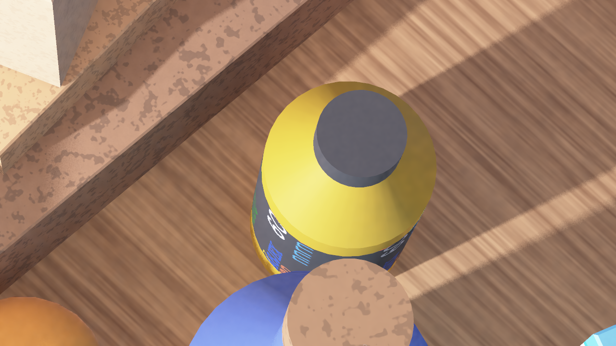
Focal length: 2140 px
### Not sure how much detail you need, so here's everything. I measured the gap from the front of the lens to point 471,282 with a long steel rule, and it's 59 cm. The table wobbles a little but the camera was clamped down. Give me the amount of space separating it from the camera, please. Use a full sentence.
The z-distance from the camera to point 471,282 is 59 cm.

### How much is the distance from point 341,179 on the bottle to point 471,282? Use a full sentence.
The distance from point 341,179 on the bottle to point 471,282 is 9.4 cm.

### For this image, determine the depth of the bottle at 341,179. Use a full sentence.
The range from the camera to the bottle at 341,179 is 50.8 cm.

